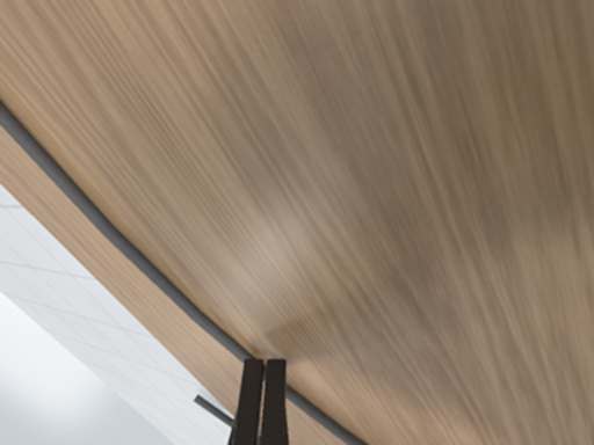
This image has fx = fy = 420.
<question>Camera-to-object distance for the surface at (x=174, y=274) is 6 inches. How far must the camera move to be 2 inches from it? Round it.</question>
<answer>4 inches</answer>
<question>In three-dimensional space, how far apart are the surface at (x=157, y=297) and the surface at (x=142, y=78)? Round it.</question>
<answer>approx. 4 inches</answer>
